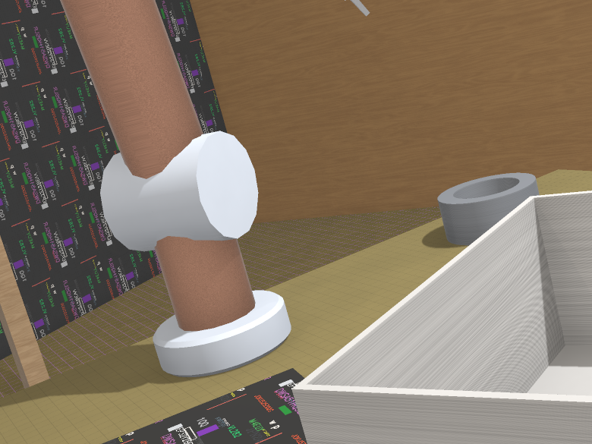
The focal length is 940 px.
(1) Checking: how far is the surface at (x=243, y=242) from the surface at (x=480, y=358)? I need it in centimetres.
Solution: approximately 415.8 cm
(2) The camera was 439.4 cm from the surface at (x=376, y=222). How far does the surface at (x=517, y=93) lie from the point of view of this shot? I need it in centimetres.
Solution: approximately 396.3 cm
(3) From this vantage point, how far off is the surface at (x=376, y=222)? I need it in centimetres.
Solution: 439.4 cm
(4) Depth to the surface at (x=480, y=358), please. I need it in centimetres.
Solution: approximately 58.8 cm
